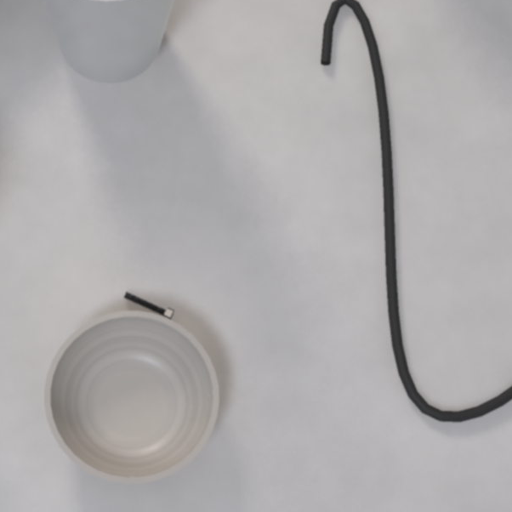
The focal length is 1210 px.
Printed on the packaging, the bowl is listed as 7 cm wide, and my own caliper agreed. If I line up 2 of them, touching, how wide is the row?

14 cm

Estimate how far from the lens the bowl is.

50.5 cm

